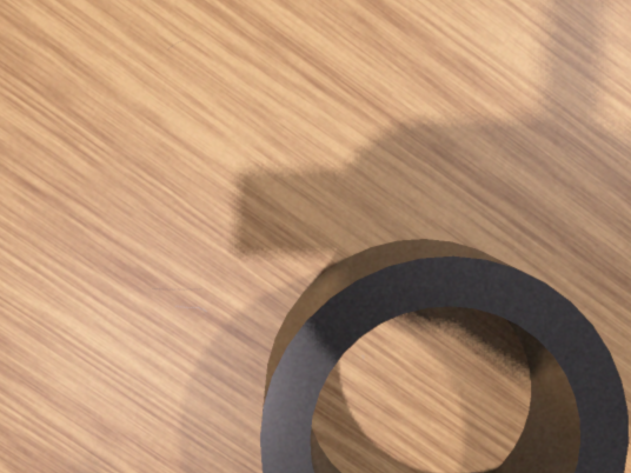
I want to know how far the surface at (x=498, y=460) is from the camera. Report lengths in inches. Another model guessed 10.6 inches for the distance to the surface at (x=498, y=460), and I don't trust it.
11.2
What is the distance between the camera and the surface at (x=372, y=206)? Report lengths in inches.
10.8
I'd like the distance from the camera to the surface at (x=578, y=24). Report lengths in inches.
10.7
